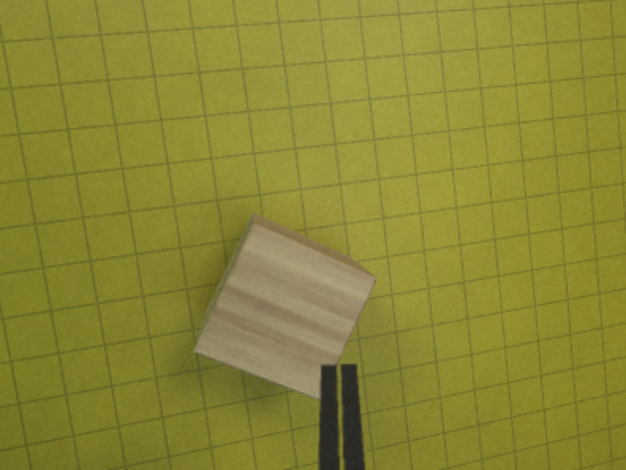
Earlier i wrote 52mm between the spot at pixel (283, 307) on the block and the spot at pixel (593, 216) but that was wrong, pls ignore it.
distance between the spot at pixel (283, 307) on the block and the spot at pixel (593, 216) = 212mm
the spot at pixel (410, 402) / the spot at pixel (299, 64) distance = 209mm
